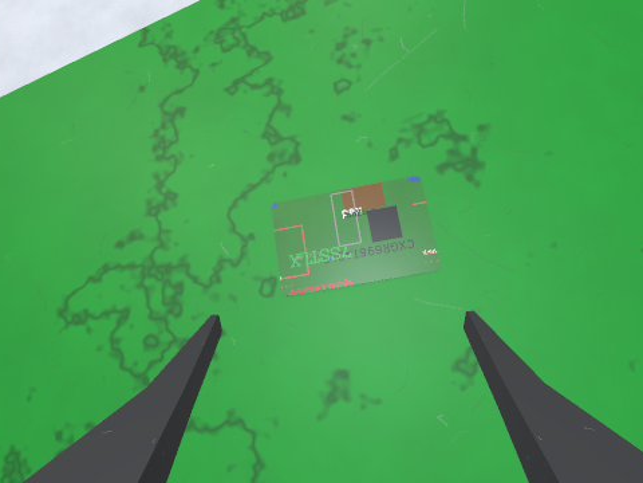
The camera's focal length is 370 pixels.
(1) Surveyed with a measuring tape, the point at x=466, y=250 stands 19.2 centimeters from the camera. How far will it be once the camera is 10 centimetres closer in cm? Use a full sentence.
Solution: It works out to 9.2 centimetres.
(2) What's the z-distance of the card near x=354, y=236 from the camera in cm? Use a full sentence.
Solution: Measured from the camera, the card near x=354, y=236 is 20.2 centimetres away.
